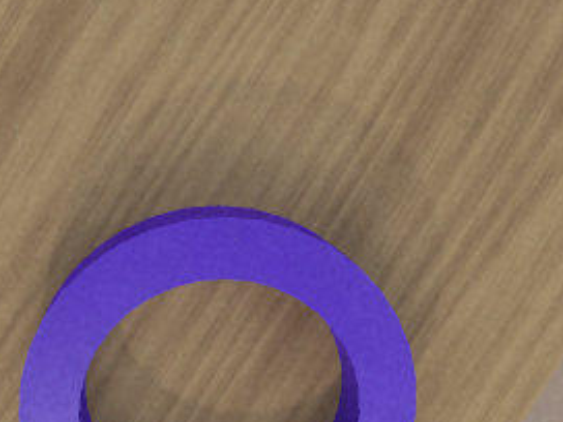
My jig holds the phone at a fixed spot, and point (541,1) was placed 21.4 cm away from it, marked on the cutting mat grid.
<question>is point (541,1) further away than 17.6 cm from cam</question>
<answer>yes</answer>
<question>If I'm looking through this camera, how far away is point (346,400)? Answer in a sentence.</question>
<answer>The depth of point (346,400) is 21.2 cm.</answer>
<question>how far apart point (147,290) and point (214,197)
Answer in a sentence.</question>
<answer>The direct distance between point (147,290) and point (214,197) works out to 3.1 cm.</answer>
